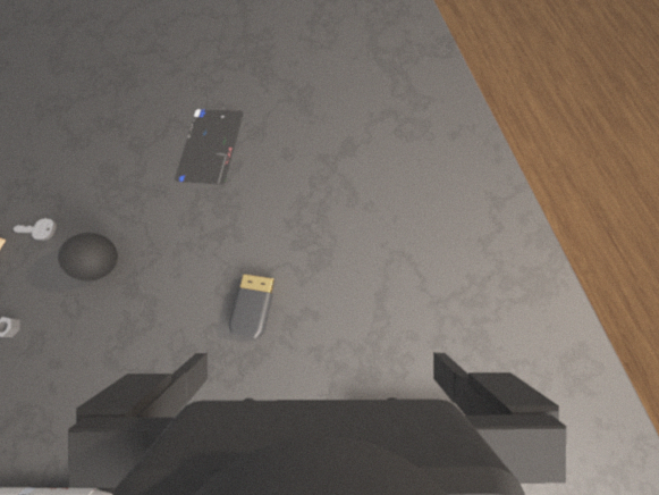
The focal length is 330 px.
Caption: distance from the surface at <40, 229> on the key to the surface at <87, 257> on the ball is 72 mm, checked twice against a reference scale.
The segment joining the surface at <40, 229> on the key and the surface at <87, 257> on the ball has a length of 72 mm.
